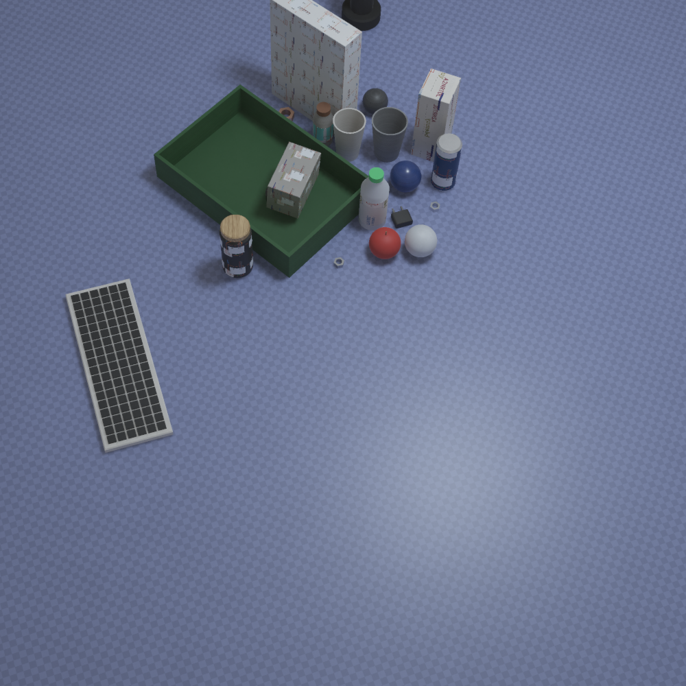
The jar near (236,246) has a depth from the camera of 8 feet.
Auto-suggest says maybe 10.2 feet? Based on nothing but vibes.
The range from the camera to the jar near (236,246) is 8 feet.
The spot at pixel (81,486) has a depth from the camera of 7.6 feet.
